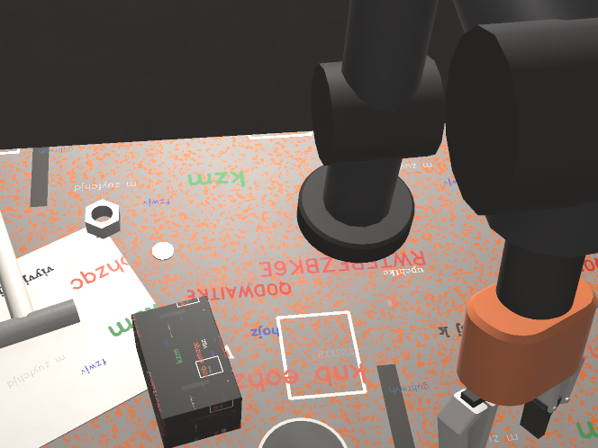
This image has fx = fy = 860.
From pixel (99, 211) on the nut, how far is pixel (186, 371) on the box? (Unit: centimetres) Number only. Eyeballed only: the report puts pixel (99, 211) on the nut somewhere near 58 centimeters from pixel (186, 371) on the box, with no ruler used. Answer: 27.7
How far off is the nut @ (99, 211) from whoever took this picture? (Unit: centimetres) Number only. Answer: 101
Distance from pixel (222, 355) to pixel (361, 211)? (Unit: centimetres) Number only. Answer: 24.6
